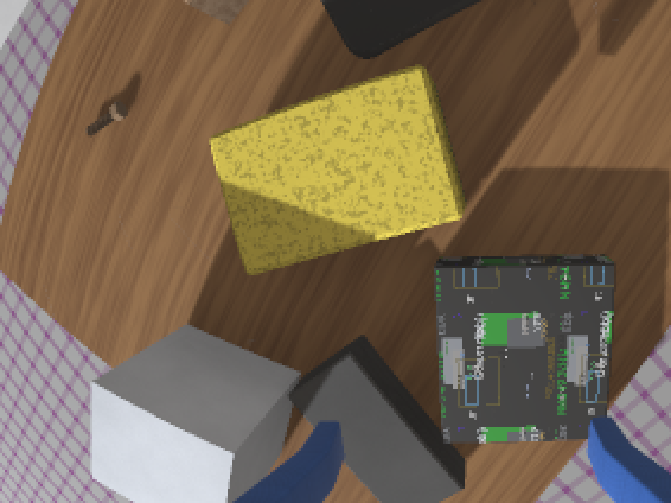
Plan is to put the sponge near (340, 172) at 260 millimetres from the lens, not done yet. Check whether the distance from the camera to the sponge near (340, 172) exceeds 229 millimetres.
nope
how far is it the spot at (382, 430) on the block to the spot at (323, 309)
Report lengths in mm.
63
